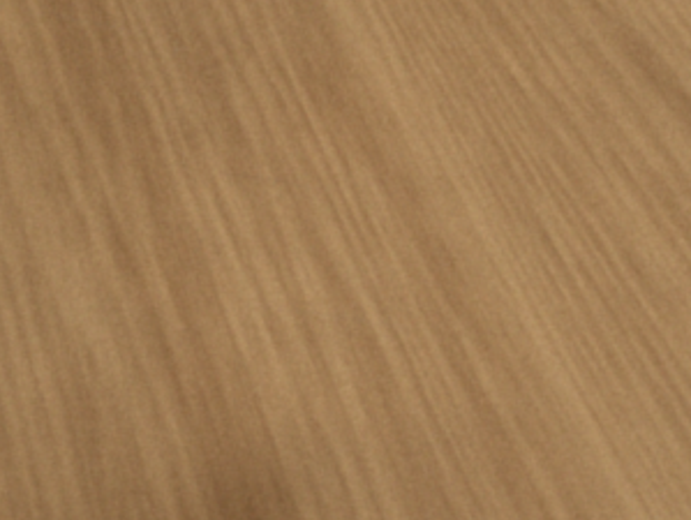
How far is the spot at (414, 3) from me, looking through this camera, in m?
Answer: 0.32 m
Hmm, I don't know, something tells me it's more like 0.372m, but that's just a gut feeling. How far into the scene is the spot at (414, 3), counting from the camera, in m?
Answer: 0.32 m
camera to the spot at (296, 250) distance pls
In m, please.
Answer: 0.242 m
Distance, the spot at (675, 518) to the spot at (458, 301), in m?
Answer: 0.067 m
